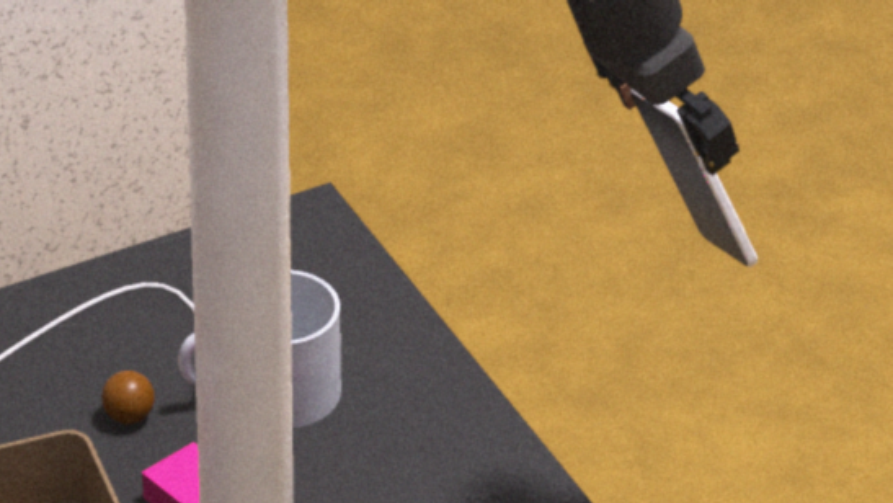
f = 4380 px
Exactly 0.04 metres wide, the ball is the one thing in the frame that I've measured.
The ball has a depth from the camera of 3.35 metres.
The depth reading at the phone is 3.08 metres.
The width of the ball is 0.04 metres.
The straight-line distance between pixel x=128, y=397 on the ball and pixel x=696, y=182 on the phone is 0.51 metres.
